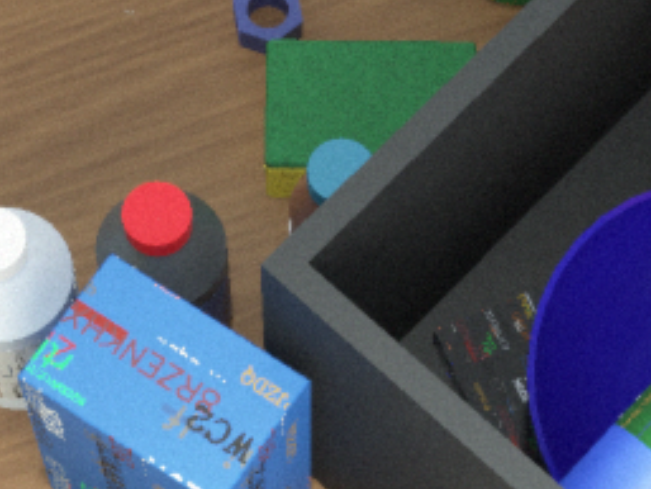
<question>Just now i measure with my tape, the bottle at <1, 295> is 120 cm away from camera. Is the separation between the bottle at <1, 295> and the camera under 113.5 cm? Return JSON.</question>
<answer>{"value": false}</answer>
